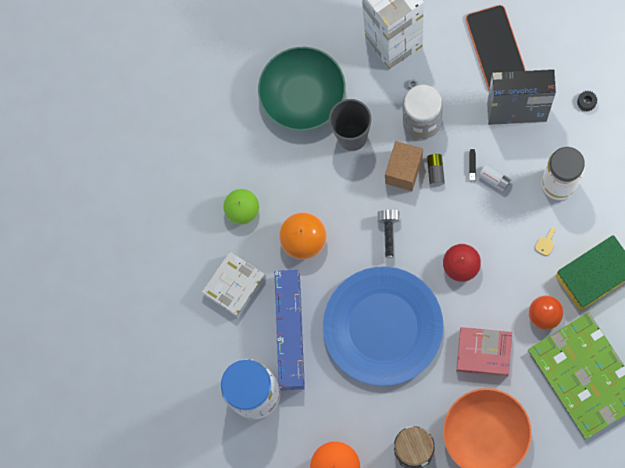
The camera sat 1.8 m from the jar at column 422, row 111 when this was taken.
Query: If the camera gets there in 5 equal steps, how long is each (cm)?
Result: 36 centimeters
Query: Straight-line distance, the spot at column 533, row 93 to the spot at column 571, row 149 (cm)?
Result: 8 centimeters
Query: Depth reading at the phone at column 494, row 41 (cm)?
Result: 190 centimeters
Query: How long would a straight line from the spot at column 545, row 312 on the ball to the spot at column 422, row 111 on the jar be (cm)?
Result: 29 centimeters
